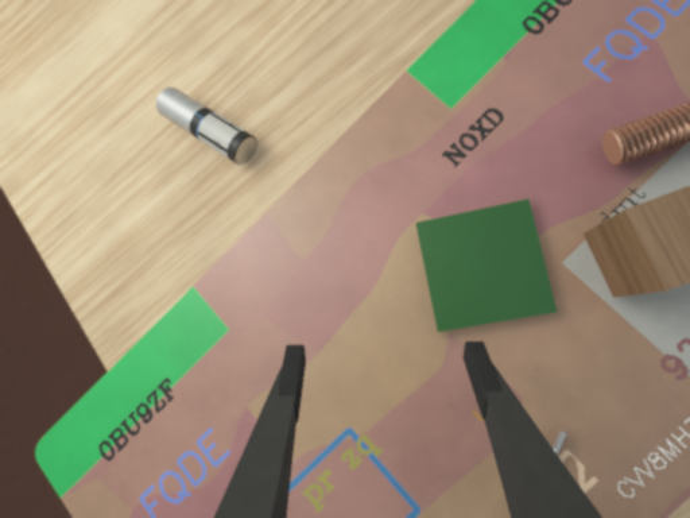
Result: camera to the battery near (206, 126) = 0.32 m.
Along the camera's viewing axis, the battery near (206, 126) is 0.32 m out.
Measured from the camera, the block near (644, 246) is 0.216 m away.
